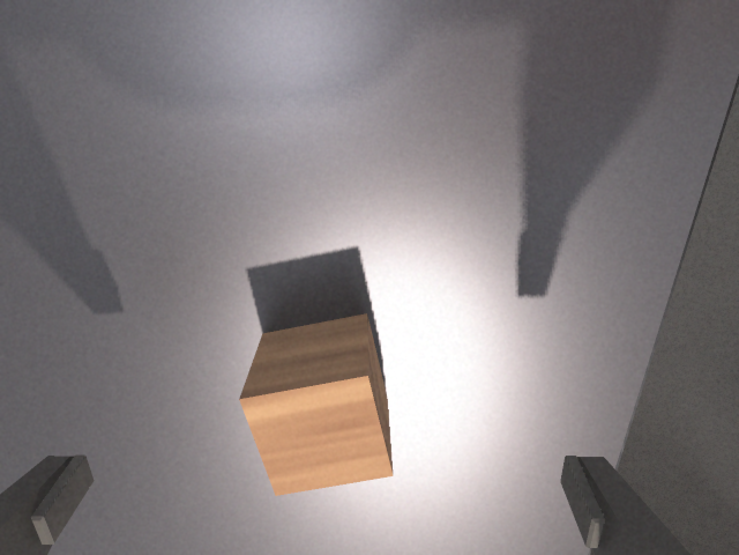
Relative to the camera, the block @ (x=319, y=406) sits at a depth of 0.1 meters.
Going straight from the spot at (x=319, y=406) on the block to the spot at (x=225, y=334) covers 0.03 meters.
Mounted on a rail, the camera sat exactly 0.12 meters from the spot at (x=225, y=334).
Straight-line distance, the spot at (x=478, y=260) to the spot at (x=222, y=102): 0.06 meters.
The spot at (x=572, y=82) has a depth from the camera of 0.1 meters.
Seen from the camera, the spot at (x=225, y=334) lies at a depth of 0.12 meters.
